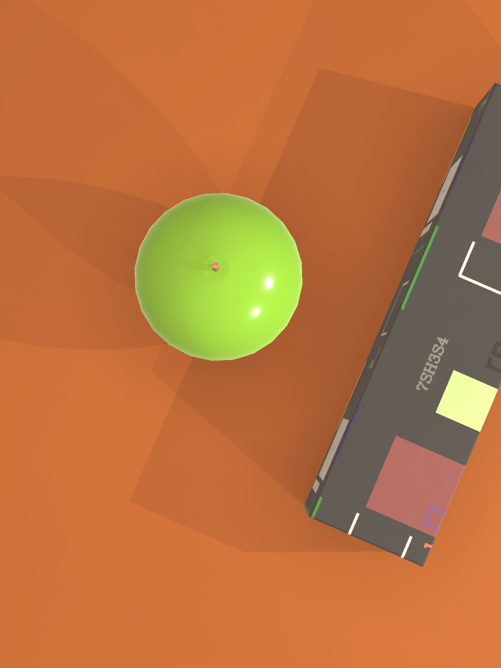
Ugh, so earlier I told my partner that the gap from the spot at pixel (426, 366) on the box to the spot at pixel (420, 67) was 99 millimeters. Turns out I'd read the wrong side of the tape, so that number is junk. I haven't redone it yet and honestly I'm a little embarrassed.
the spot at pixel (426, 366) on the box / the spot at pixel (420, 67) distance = 138 millimeters.
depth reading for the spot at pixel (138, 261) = 378 millimeters.
